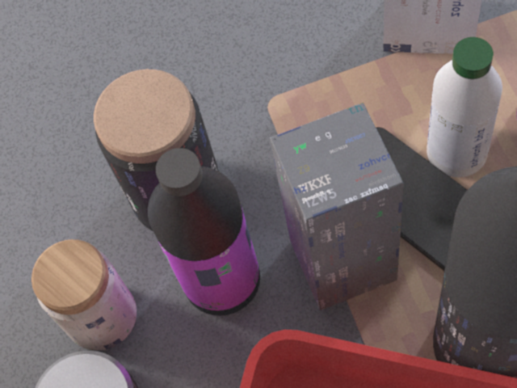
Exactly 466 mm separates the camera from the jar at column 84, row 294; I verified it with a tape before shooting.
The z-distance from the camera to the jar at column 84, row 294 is 466 mm.
